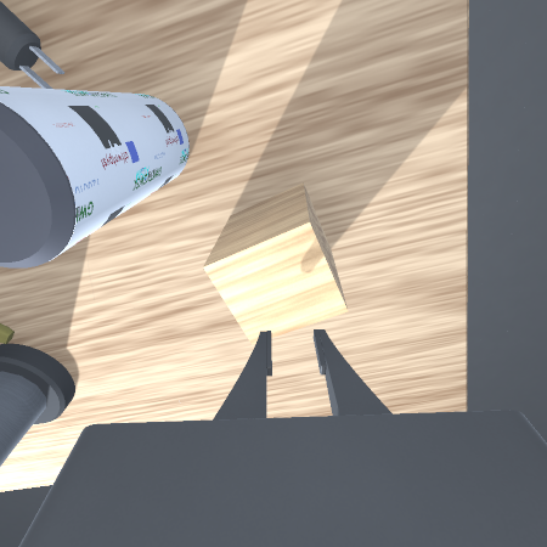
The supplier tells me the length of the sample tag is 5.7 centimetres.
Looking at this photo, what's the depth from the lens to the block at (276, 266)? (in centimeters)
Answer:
15.8
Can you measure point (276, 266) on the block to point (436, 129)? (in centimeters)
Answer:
13.9
